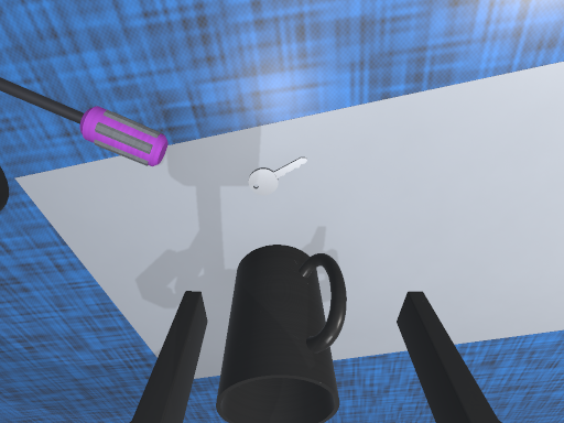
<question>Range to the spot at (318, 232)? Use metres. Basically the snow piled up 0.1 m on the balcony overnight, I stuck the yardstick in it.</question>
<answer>The camera depth at the spot at (318, 232) is 0.248 m.</answer>
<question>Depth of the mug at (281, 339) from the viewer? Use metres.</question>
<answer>The mug at (281, 339) has a depth from the camera of 0.176 m.</answer>
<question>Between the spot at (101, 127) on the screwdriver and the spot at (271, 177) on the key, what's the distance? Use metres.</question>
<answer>The 3D distance between the spot at (101, 127) on the screwdriver and the spot at (271, 177) on the key comes to 0.113 m.</answer>
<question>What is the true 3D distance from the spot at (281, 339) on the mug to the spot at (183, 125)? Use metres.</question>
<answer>Measured point to point, the spot at (281, 339) on the mug and the spot at (183, 125) are 0.156 m apart.</answer>
